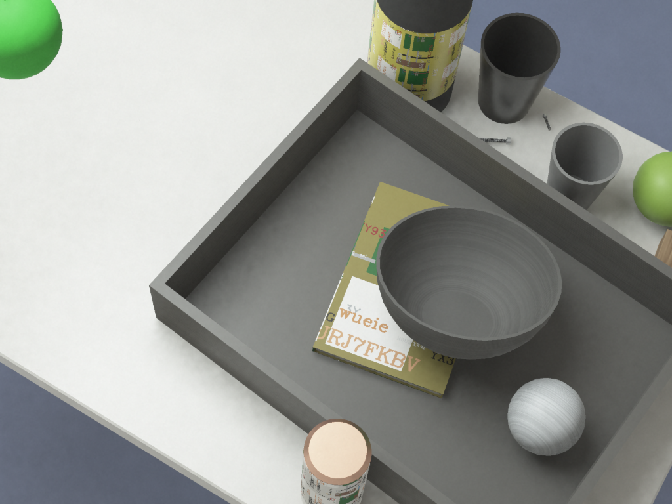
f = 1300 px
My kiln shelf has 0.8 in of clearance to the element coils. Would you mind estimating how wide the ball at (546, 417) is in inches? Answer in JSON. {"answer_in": 2.6}
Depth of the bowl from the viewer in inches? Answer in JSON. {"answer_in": 47.1}
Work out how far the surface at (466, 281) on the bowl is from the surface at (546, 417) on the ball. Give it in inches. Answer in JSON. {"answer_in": 6.4}
